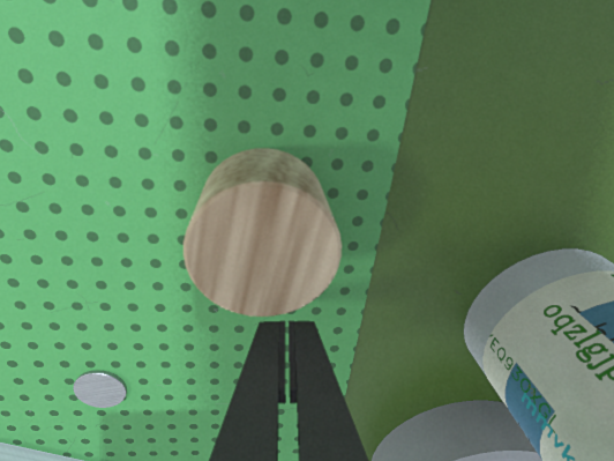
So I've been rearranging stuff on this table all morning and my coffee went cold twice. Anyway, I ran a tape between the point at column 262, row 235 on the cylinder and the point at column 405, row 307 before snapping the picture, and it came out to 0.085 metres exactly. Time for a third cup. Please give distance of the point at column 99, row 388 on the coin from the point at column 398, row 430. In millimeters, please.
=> about 142 mm
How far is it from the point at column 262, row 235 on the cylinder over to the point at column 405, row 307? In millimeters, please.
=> 85 mm
